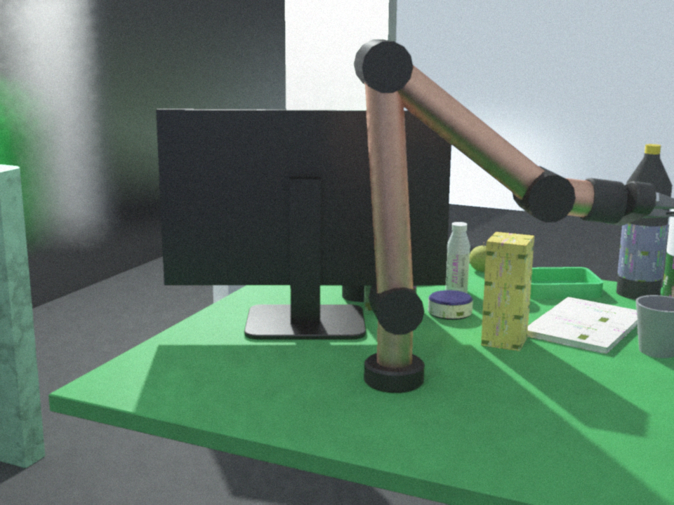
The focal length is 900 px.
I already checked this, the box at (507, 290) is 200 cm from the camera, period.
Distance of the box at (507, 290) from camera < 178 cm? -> Nope.
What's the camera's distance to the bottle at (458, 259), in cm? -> About 239 cm.
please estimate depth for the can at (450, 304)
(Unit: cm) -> About 221 cm.
